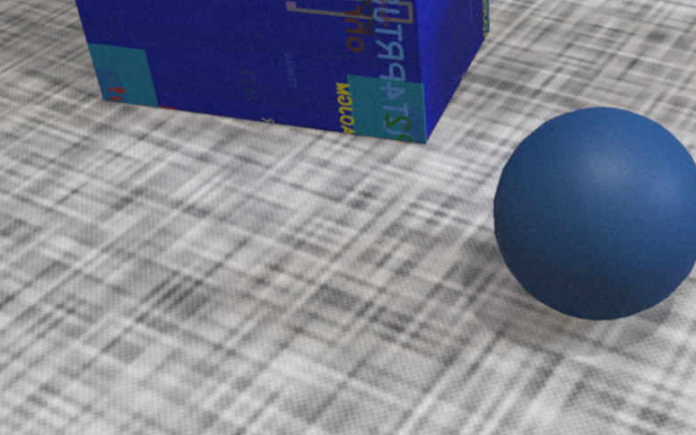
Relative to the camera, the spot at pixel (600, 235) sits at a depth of 19.2 cm.
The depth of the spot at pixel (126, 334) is 23.1 cm.
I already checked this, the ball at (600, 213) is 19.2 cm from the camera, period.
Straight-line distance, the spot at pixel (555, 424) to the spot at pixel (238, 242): 9 cm.
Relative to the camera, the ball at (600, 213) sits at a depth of 19.2 cm.
